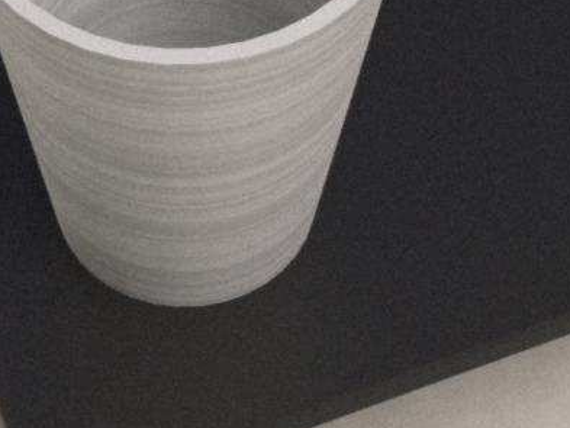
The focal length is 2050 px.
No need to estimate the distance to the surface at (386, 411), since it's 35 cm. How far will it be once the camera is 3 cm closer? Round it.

32 cm

